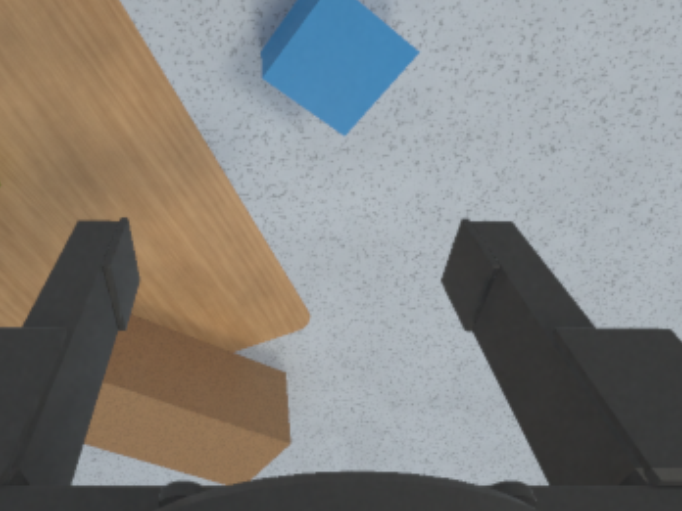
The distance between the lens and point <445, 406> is 0.469 m.
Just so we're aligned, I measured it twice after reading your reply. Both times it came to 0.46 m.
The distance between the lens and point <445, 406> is 0.46 m.
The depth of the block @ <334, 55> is 0.185 m.
